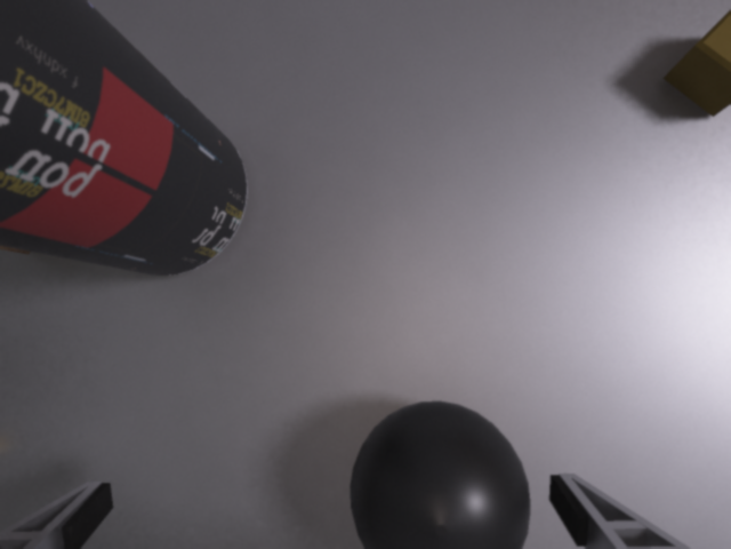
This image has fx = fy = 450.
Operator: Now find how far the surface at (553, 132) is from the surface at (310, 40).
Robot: about 8 cm
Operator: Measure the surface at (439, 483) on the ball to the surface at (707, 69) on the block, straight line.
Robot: about 13 cm
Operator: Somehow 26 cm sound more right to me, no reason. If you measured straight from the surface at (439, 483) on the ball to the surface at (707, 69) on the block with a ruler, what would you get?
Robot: about 13 cm
